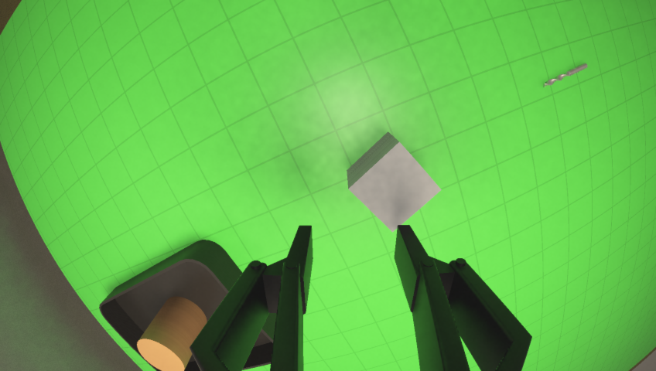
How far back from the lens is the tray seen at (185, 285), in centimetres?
25.1 centimetres
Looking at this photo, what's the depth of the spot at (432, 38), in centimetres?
17.8 centimetres
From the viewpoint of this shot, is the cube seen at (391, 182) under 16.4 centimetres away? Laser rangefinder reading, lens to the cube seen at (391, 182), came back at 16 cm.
yes
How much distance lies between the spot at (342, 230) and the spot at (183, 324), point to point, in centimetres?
16.2 centimetres
